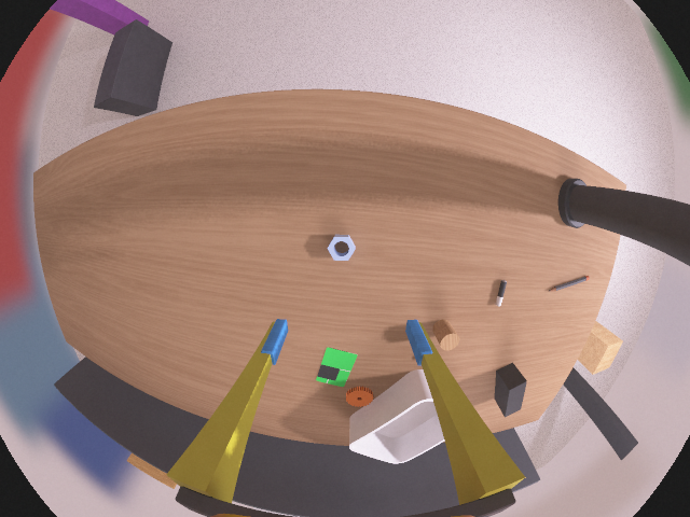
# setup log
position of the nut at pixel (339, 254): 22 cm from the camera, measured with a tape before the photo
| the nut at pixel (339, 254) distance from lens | 22 cm |
